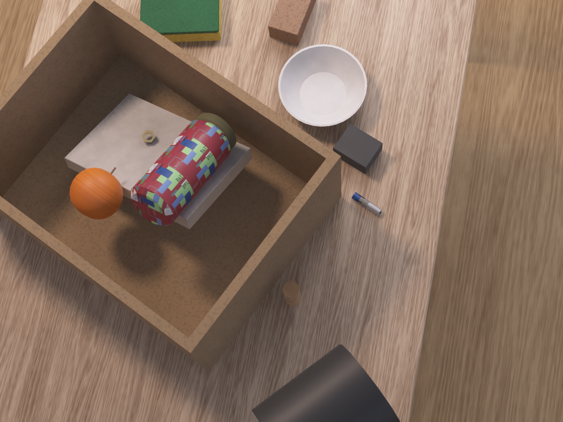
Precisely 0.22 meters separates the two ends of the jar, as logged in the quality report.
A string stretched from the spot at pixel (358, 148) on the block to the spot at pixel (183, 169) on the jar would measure 0.36 meters.
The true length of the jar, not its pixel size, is 0.22 meters.
